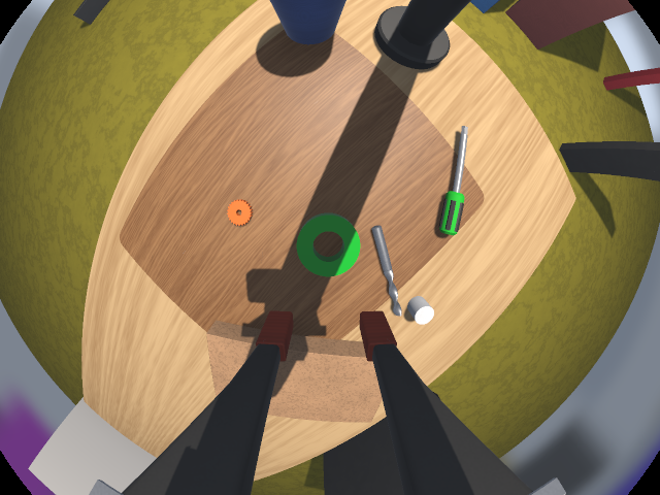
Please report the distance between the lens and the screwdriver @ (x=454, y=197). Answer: The depth is 9.2 in.
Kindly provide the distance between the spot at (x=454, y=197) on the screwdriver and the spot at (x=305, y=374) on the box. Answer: Roughly 10.6 in in a straight line.
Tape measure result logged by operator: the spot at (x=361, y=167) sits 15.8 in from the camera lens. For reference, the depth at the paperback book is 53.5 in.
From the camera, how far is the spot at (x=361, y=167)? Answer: 15.8 in, going by the figure you gave.
